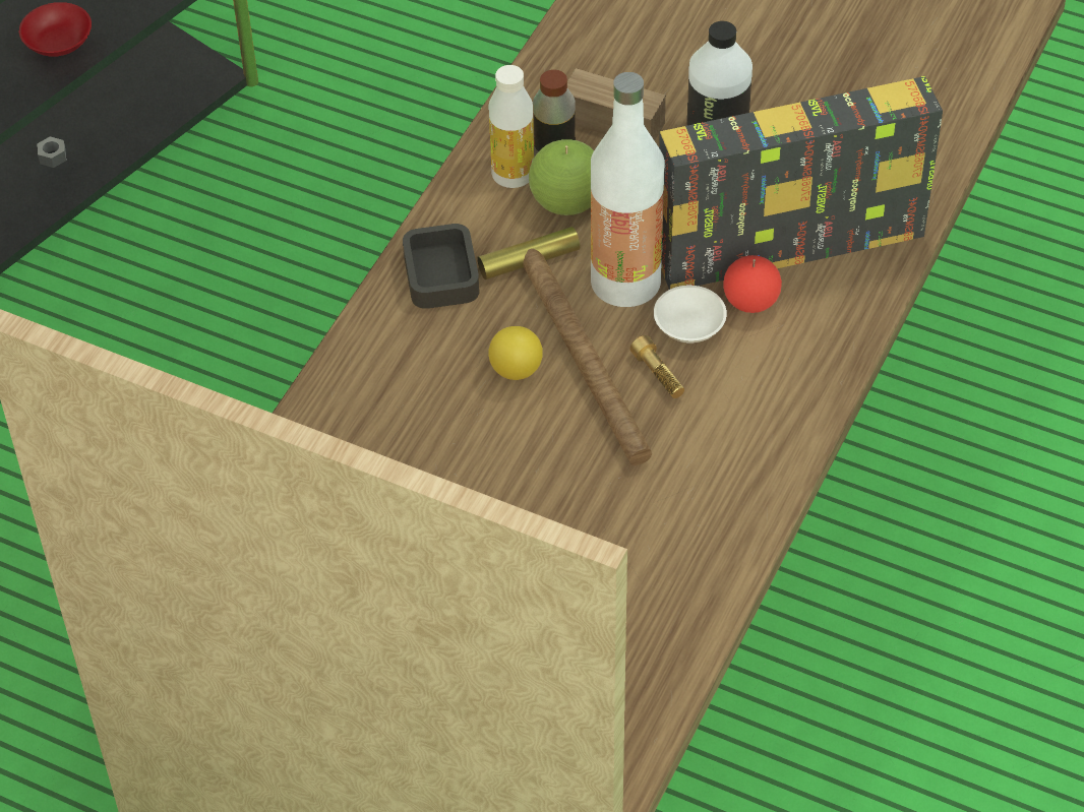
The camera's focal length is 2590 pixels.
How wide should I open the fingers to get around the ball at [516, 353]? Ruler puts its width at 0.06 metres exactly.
0.06 metres.

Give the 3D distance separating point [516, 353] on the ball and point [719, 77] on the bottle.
0.44 metres.

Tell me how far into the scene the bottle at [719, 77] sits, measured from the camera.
3.13 metres.

